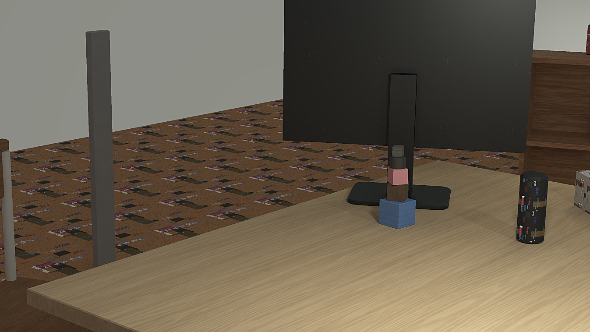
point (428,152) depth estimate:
6.53 m
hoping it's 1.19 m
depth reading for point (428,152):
6.53 m
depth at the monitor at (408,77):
2.25 m
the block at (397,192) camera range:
2.12 m
